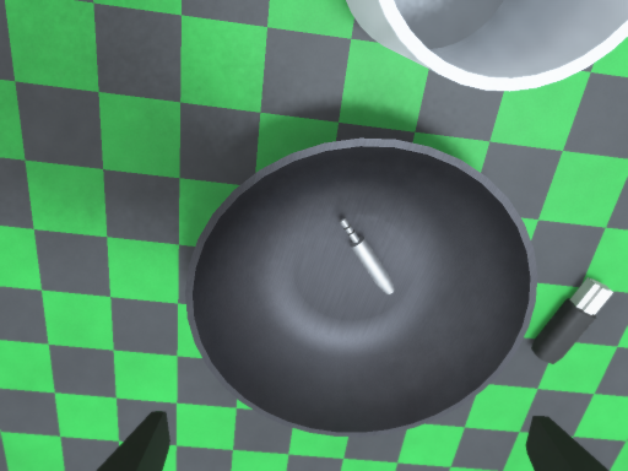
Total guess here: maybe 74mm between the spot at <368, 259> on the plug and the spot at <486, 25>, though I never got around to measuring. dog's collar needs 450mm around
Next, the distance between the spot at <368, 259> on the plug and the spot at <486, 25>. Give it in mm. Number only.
110
